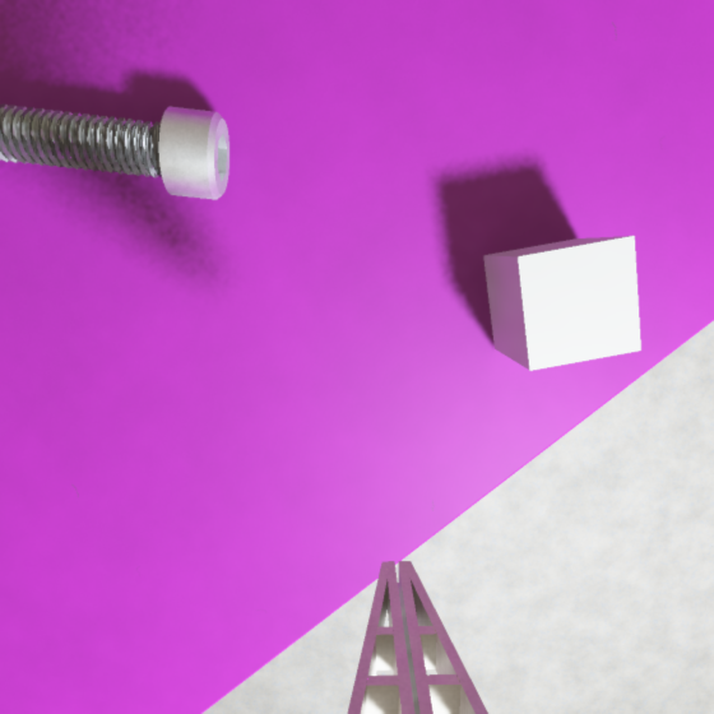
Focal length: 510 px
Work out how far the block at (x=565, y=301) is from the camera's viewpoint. 0.184 m
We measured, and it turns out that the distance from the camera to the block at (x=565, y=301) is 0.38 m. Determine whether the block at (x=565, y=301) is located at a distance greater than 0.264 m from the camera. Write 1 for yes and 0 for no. 1
